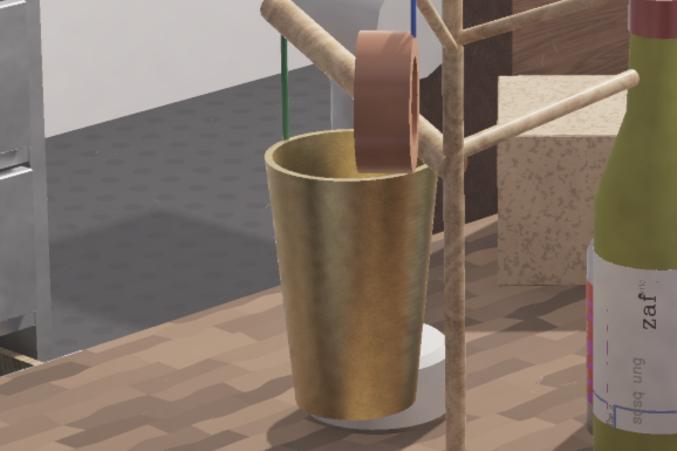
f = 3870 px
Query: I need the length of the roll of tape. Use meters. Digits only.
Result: 0.05
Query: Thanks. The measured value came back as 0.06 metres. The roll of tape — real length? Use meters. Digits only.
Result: 0.06
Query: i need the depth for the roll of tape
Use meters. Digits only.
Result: 1.62
